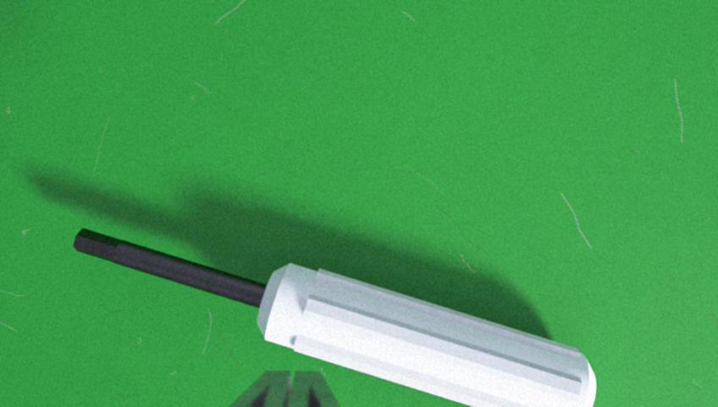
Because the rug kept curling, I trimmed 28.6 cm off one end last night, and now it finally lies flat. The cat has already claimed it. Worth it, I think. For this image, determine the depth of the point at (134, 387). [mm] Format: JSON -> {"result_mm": 166}
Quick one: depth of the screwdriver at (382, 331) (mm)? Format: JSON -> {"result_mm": 142}
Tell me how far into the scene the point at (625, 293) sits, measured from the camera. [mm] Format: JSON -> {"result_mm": 159}
